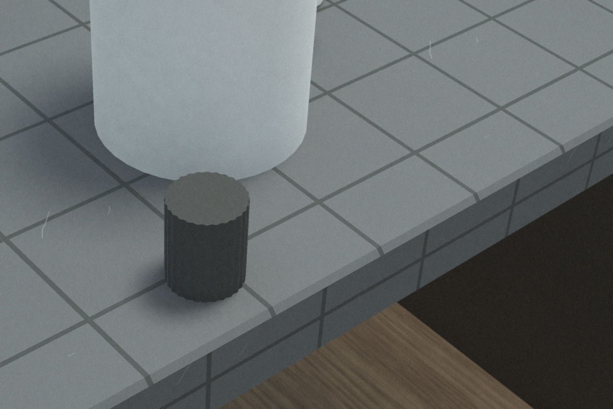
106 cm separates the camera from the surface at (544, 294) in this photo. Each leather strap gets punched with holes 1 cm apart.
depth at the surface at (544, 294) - 106 cm
